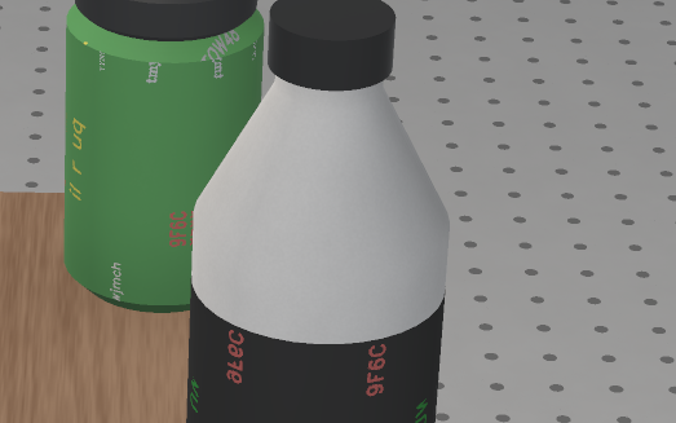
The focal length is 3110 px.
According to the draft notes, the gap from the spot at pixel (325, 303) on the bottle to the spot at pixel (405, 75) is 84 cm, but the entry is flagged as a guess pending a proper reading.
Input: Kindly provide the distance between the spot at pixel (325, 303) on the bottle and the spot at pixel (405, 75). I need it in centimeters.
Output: Approximately 227.2 cm.
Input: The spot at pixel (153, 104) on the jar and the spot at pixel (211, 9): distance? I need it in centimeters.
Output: Approximately 3.4 cm.
